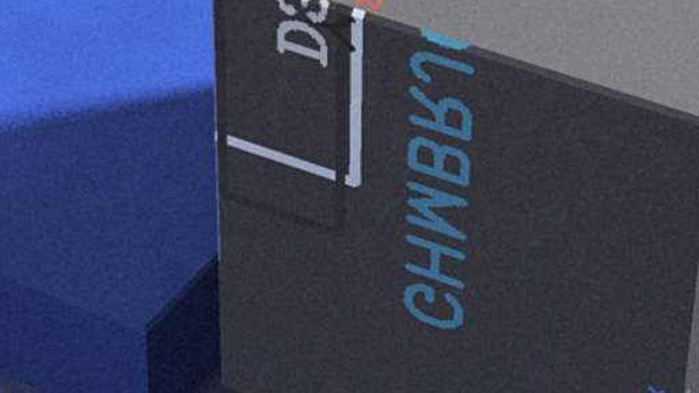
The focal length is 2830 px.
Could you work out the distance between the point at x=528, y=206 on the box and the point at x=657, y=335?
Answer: The distance is about 2.5 cm.
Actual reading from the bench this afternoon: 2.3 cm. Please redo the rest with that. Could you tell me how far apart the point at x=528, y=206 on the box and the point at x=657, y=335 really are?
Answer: According to the information above, 2.3 cm.
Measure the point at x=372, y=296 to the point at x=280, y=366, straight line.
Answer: Straight line: 2.3 cm.
